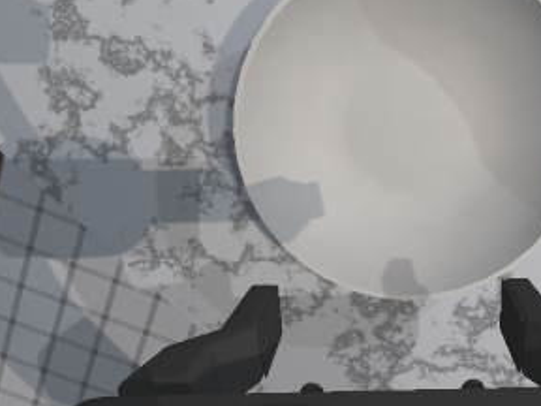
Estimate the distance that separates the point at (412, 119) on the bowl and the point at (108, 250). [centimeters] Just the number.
20.9
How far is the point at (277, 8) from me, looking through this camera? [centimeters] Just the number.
26.2
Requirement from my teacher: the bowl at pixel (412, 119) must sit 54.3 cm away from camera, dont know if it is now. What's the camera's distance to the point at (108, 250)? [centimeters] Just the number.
36.9
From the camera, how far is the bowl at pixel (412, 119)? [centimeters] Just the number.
29.8
